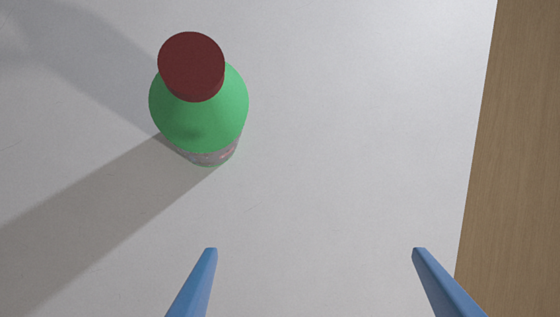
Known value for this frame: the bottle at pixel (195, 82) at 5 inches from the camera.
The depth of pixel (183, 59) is 5 inches.
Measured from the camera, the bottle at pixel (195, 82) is 5 inches away.
